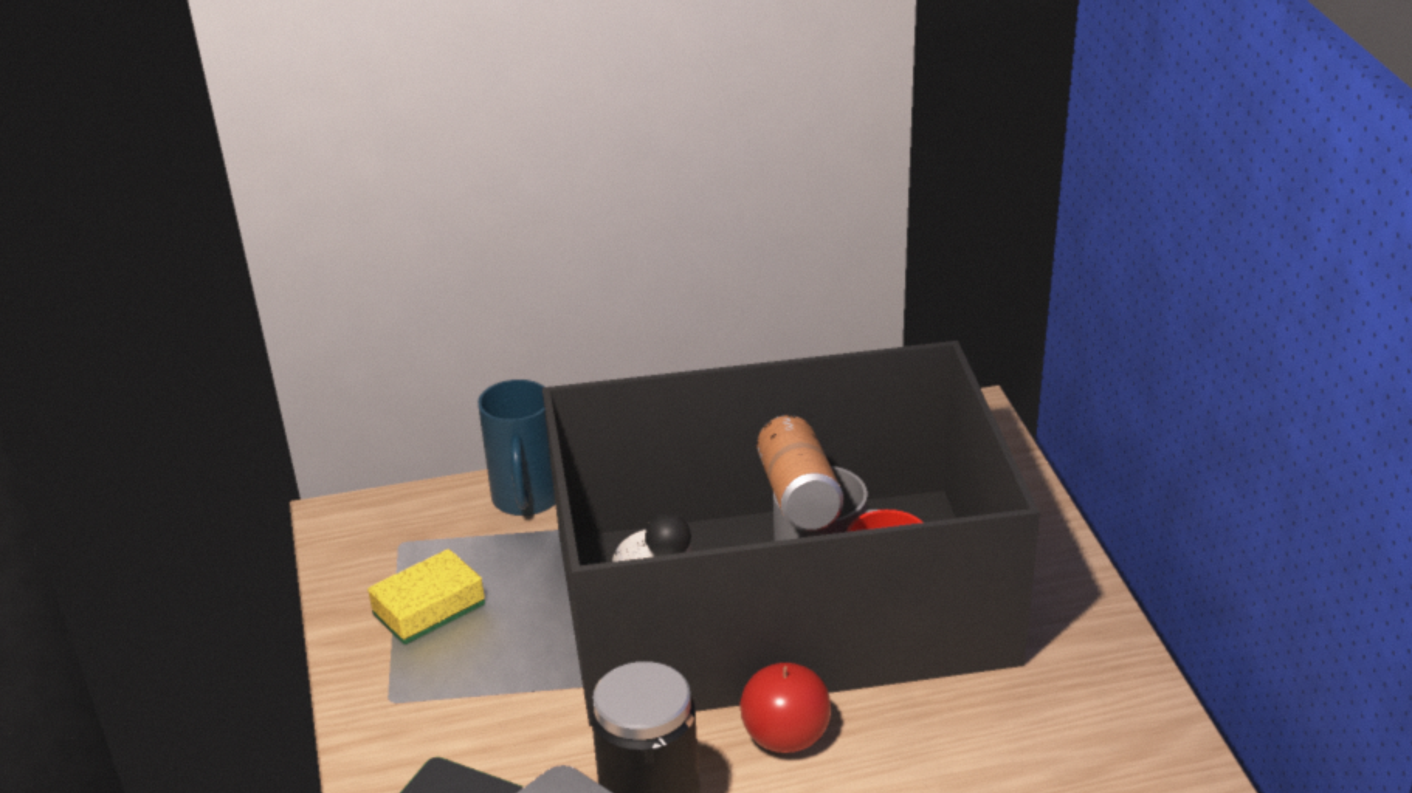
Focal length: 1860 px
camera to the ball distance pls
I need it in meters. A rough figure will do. The ball sits about 1.6 m away.
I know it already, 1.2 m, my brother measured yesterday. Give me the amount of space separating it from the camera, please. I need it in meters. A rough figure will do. 1.2 m from the camera.
